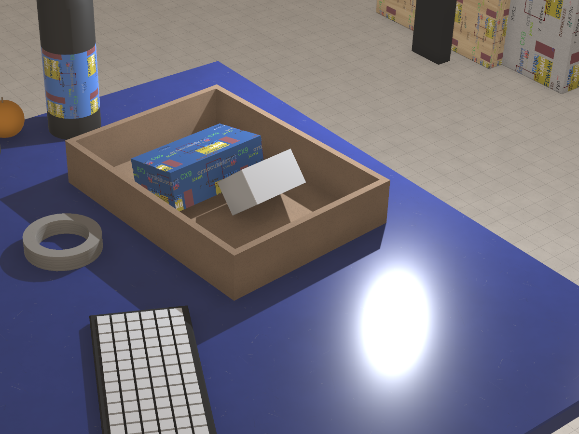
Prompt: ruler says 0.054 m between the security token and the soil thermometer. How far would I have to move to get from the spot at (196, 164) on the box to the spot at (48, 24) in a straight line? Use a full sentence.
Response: A string stretched from the spot at (196, 164) on the box to the spot at (48, 24) would measure 0.3 m.

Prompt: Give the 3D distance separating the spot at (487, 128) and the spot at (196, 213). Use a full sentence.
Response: From the spot at (487, 128) to the spot at (196, 213) it is 2 m.

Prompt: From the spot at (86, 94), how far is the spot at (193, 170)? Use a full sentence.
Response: Measured in 3D, the distance from the spot at (86, 94) to the spot at (193, 170) is 0.3 m.

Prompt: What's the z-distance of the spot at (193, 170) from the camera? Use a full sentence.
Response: The camera is separated from the spot at (193, 170) by 1.7 m.

